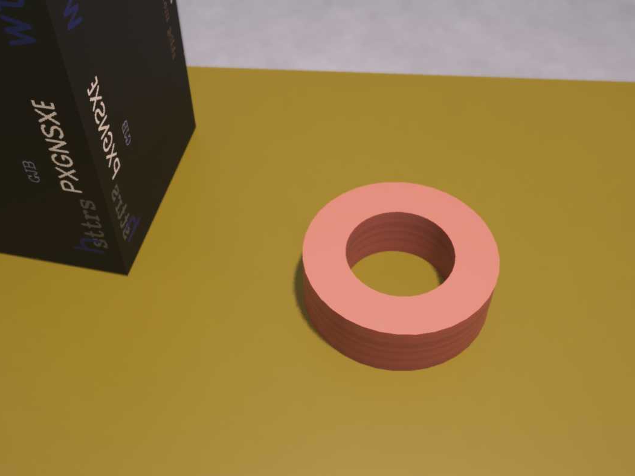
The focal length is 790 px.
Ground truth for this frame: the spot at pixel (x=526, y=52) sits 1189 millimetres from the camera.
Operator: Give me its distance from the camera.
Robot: 1189 millimetres
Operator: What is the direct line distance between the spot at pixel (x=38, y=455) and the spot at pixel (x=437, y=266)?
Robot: approximately 109 millimetres
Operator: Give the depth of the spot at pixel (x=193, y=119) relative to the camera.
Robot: approximately 245 millimetres
